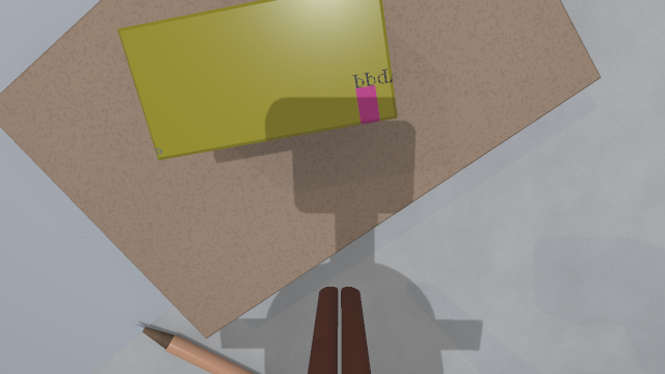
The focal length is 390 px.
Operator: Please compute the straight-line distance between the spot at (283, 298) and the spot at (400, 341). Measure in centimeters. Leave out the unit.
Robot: 6.5
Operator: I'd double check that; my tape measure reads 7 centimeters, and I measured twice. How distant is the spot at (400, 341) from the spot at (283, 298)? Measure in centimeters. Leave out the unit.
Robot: 7
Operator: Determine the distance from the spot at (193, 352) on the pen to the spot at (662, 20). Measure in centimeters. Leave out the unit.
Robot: 27.5
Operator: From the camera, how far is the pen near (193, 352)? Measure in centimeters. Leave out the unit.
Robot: 21.4
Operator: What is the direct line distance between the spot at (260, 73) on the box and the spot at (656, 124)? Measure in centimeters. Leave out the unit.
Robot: 19
